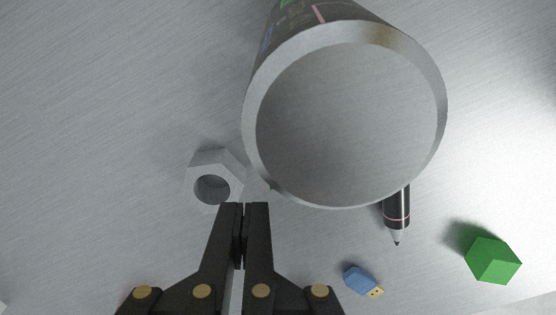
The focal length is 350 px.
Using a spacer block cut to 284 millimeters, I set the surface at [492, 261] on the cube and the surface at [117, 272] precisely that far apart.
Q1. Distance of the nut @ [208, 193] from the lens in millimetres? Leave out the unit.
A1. 239

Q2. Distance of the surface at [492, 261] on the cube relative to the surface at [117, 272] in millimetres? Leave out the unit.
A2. 284

